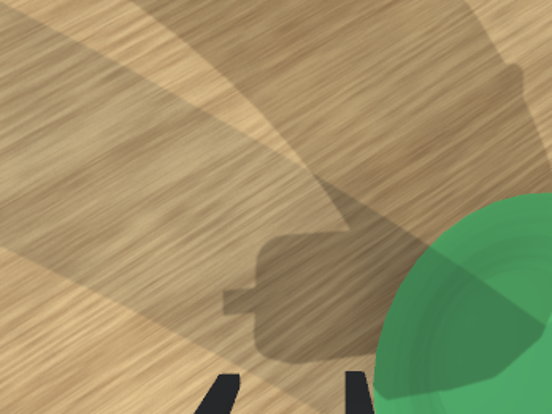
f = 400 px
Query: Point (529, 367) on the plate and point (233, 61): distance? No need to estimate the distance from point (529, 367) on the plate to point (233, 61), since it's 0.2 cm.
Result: That 0.2 cm doesn't fit this picture. I'd estimate 0.2 m.
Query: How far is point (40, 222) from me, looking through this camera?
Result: 0.176 m.
